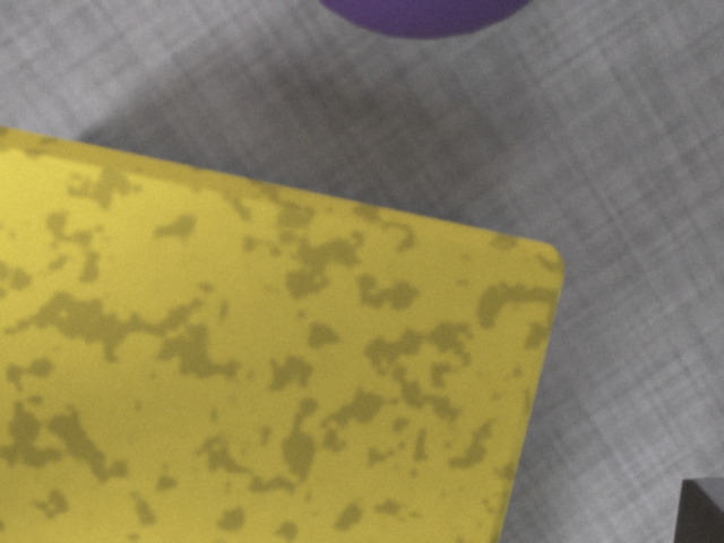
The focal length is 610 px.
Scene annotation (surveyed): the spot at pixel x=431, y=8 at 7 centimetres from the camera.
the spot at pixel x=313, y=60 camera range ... 10 centimetres
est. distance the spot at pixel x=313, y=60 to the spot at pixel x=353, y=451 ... 6 centimetres
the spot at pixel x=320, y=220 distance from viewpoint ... 7 centimetres
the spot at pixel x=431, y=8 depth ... 7 centimetres
